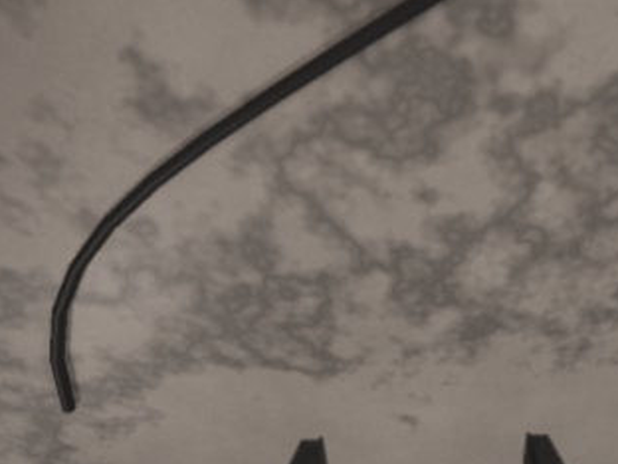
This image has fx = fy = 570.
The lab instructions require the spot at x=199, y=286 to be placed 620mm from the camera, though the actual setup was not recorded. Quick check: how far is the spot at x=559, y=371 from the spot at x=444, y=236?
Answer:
81mm
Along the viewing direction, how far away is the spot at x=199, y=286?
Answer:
204mm
